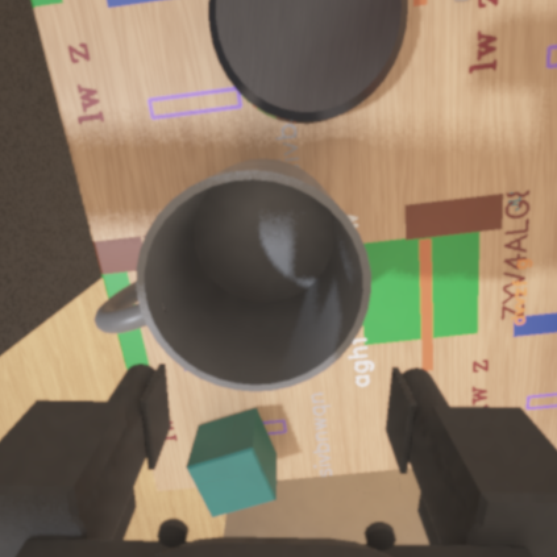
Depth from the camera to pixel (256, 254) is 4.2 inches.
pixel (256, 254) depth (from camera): 4.2 inches
